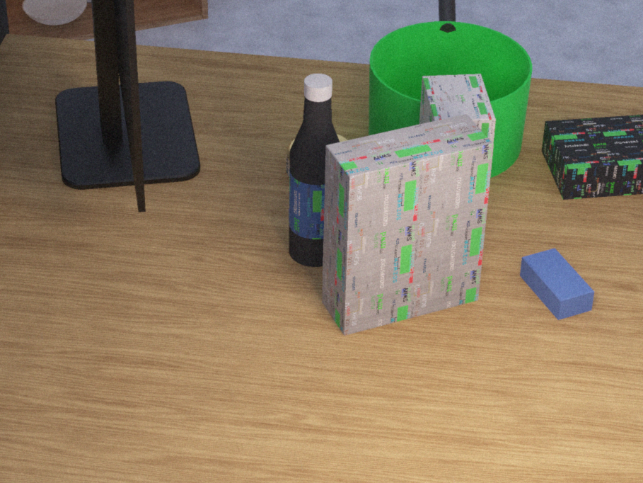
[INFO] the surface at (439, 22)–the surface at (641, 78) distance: 1.71 m
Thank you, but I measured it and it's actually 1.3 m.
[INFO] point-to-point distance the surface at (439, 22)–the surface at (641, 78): 1.3 m
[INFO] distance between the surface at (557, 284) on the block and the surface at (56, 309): 0.42 m
